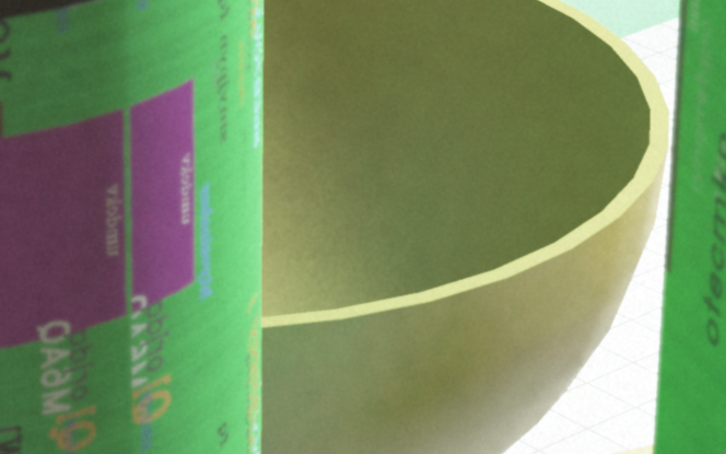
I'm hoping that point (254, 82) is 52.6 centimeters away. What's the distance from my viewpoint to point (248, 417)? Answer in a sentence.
The z-distance from the camera to point (248, 417) is 43.8 centimeters.

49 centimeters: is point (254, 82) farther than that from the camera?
nope

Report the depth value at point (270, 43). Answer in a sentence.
The range from the camera to point (270, 43) is 65.8 centimeters.

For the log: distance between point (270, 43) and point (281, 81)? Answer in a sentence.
The Euclidean distance from point (270, 43) to point (281, 81) measures 0.7 centimeters.

